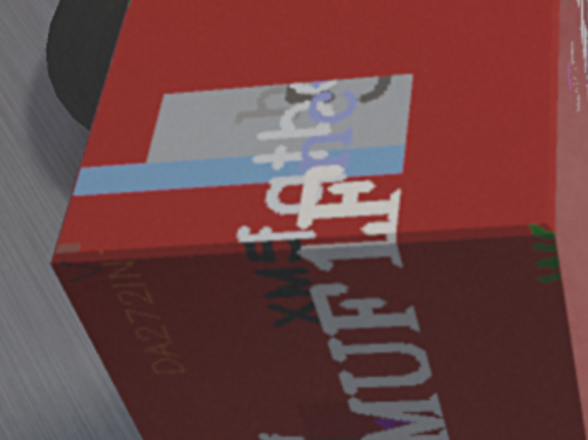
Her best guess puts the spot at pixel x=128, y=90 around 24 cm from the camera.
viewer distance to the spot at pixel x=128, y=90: 18.8 cm
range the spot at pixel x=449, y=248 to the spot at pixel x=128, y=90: 4.9 cm
